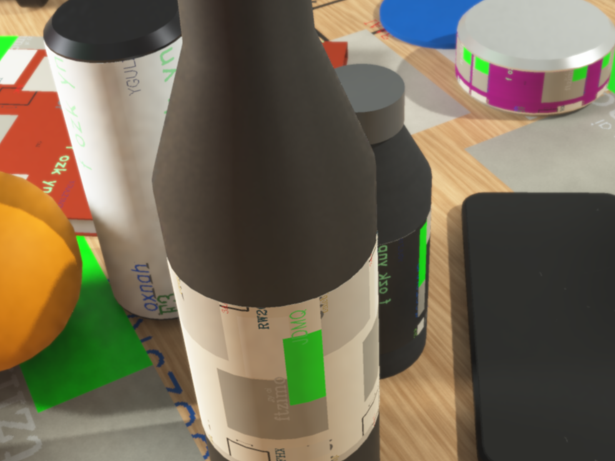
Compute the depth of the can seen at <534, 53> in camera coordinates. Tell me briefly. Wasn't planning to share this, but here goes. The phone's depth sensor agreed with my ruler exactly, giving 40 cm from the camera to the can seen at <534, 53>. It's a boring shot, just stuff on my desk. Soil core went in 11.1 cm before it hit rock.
That's 40 cm.
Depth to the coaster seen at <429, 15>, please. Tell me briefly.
Depth: 48.4 cm.
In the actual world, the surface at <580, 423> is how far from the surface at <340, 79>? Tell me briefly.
It comes to 12.5 cm.
